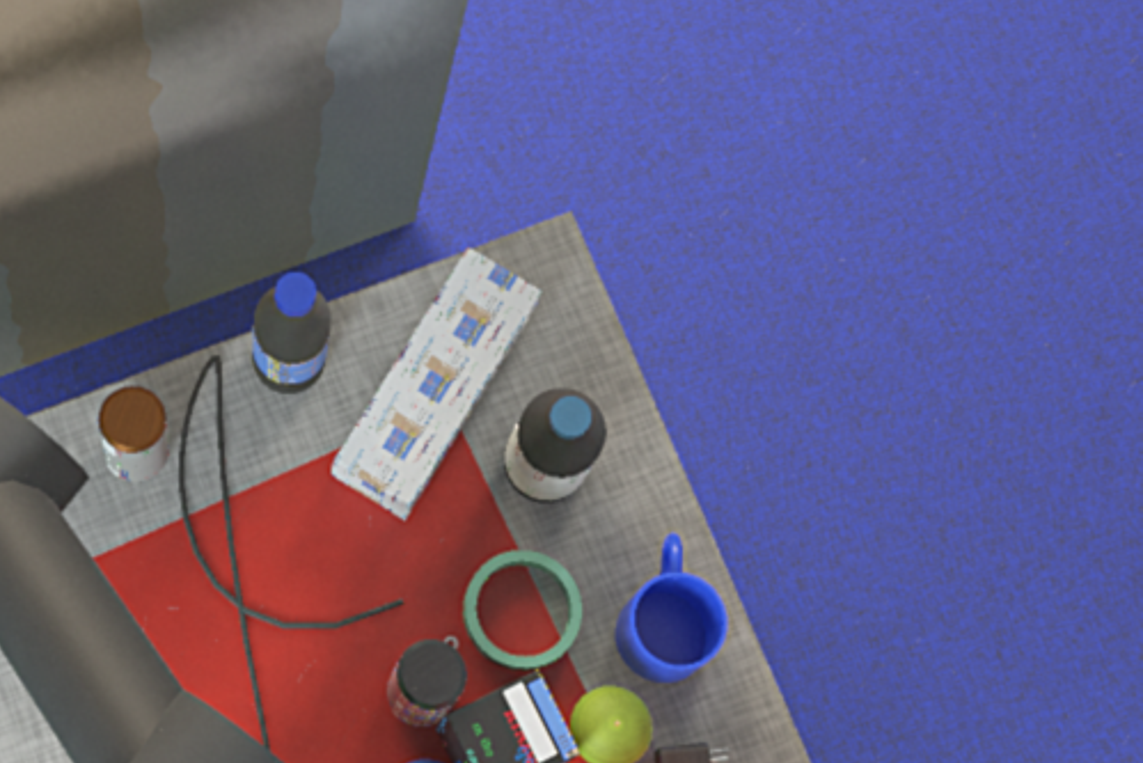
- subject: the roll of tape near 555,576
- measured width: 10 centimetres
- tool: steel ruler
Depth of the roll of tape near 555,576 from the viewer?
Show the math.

Physical size ≈ 10.0 cm (your figure)
Edges: (470, 636), (574, 584)
Size in pixels = √((574 - 470)² + (636 - 584)²) = 116 px
Focal length ≈ 2990 px
Depth = focal length · physical size / size in pixels = 2990 · 10.0 / 116 = 257.8 cm
